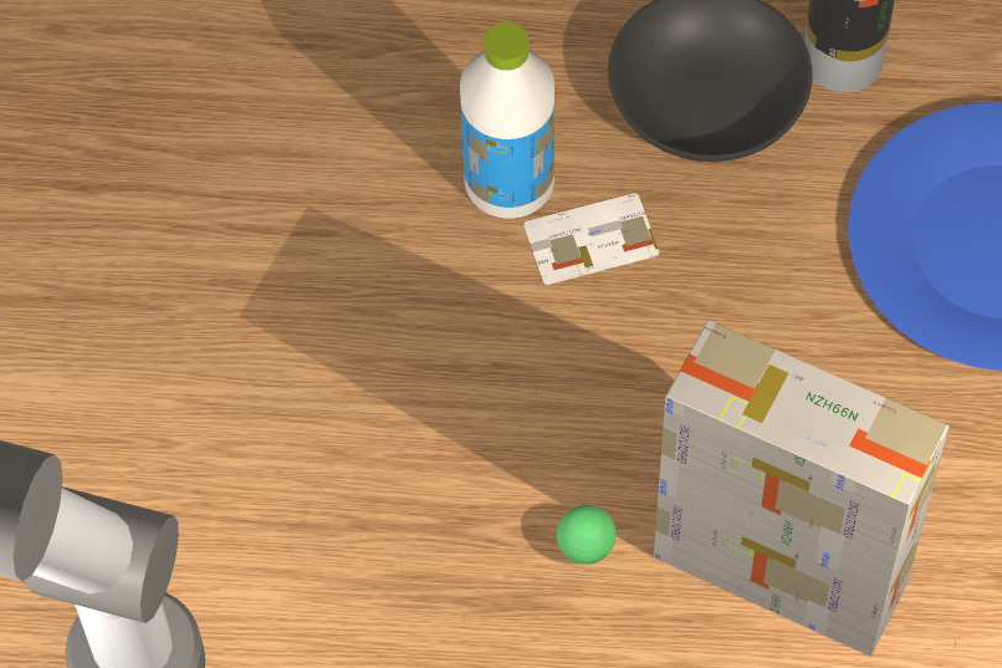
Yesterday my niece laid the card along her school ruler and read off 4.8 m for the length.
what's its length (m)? Roughly 0.08 m. The 4.8 m figure must have the wrong number or unit.
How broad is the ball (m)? Around 0.04 m
